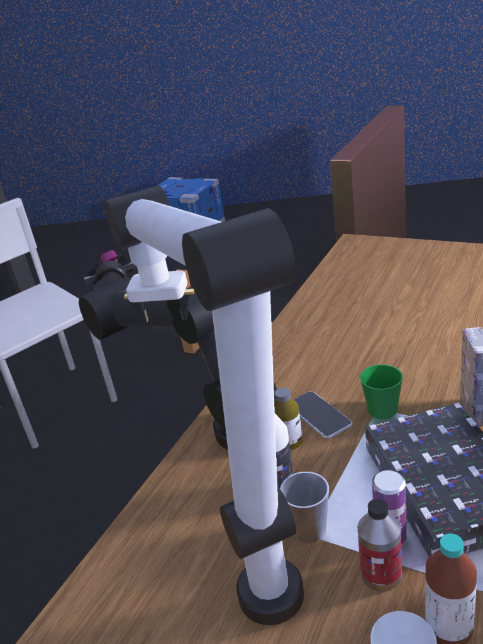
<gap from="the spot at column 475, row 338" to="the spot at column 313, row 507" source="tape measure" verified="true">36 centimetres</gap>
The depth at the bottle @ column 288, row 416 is 100 centimetres.
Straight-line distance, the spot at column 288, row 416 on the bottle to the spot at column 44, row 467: 119.8 centimetres.
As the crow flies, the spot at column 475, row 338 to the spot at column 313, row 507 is 36 centimetres.
